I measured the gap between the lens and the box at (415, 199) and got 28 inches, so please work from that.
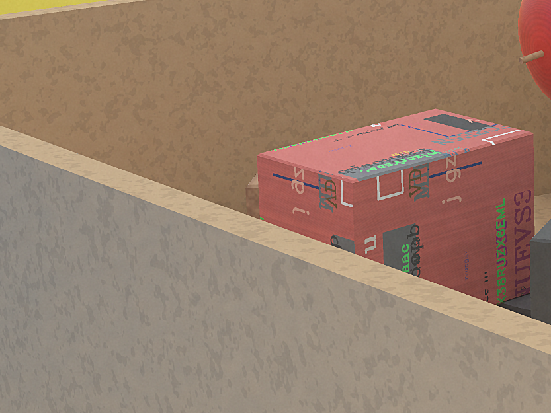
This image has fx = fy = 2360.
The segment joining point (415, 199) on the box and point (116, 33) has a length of 7 inches.
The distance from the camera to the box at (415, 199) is 28 inches.
